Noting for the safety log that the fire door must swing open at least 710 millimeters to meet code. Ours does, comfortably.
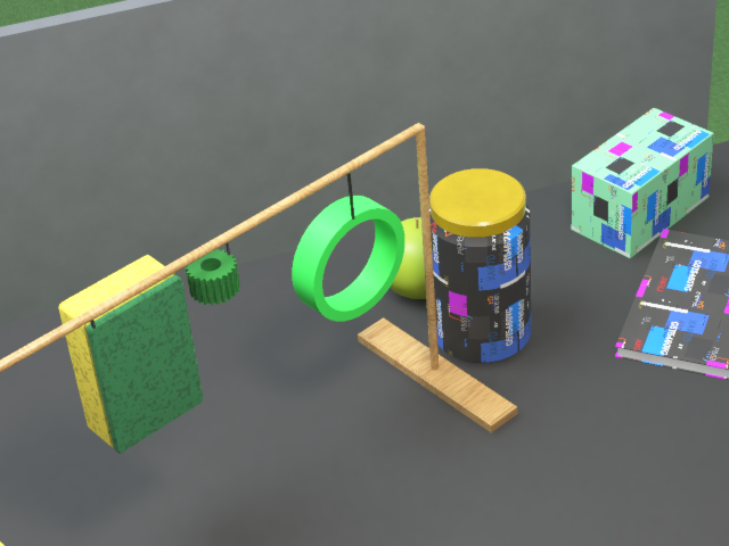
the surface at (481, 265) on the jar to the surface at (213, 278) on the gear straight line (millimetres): 272
